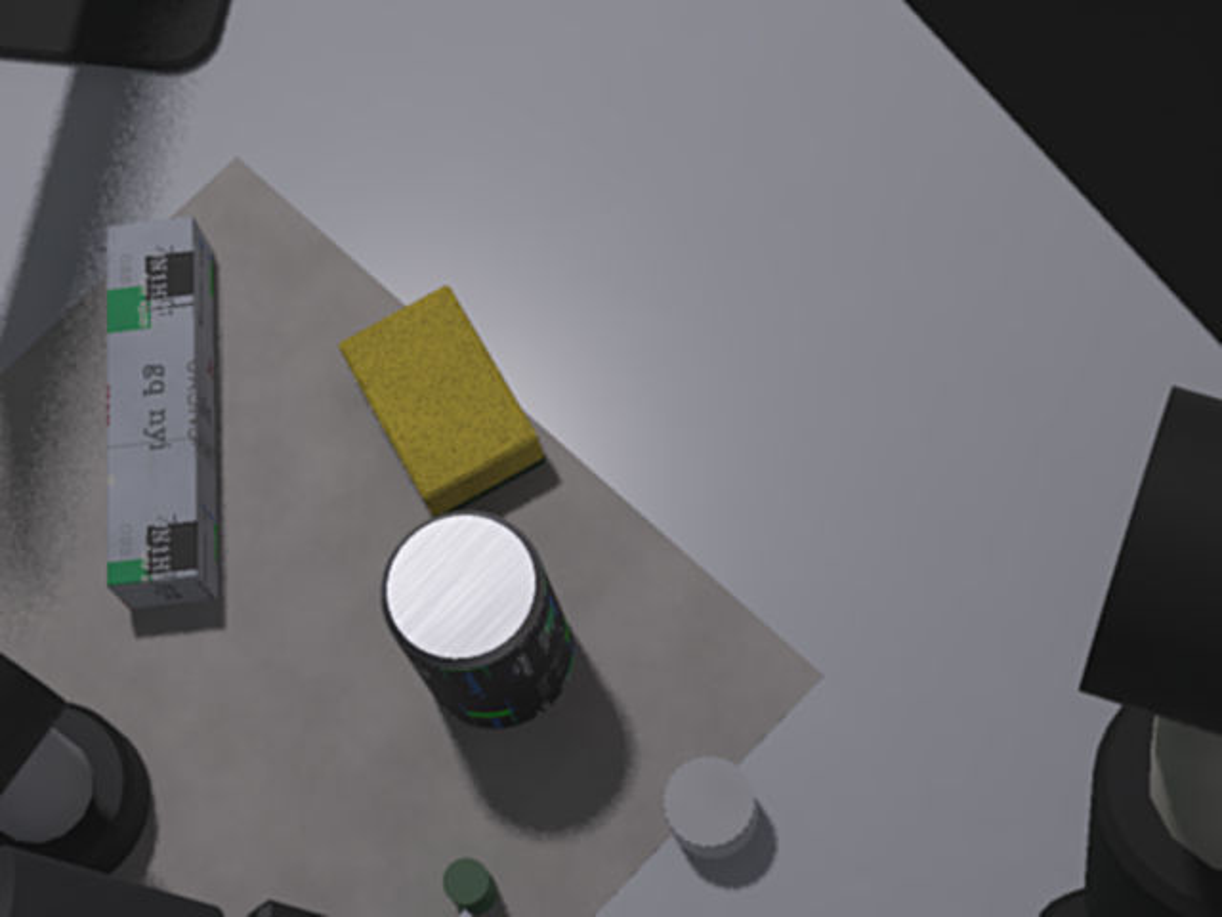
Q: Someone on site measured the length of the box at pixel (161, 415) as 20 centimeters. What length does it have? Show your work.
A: Real size = 20.0 cm (your figure)
Answer: 20.0 cm
